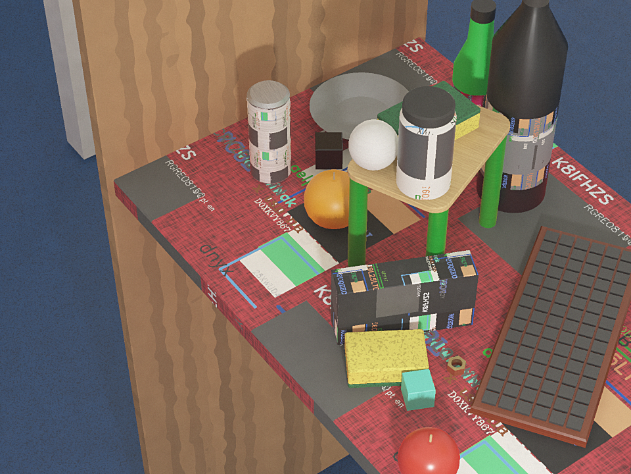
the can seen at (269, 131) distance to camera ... 1.75m
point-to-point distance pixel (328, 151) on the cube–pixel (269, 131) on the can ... 0.1m
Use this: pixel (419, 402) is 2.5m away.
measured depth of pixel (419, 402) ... 2.5m
